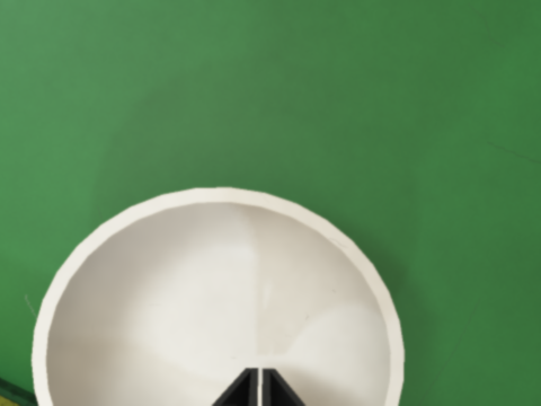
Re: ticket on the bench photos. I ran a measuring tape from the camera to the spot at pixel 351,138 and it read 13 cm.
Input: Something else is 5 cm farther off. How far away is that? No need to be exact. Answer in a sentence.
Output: Going by the figure you gave, it's 18 cm.
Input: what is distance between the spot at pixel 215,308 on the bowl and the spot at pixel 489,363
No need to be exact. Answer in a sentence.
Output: Going straight from the spot at pixel 215,308 on the bowl to the spot at pixel 489,363 covers 7 cm.
